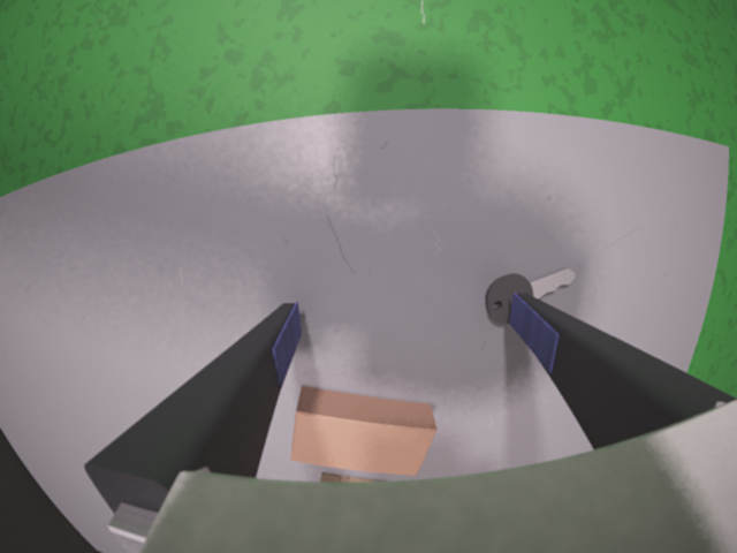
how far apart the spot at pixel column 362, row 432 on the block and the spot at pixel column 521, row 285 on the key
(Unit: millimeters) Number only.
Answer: 84
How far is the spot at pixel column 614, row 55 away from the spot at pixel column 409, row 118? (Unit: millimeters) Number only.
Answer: 95
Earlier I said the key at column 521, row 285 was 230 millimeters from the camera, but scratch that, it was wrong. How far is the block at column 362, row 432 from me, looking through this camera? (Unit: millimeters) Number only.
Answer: 131
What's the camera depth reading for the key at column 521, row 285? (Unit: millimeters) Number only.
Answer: 128
